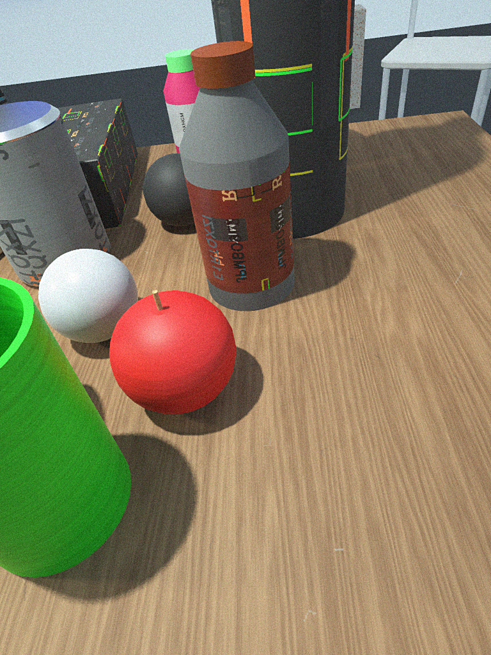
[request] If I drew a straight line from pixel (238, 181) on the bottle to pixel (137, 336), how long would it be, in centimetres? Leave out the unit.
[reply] 9.4
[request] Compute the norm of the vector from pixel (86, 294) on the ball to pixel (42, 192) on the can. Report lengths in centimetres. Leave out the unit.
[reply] 9
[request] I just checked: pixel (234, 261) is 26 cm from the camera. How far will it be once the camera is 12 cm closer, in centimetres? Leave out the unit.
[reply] 14
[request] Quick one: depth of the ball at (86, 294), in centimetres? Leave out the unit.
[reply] 24.1
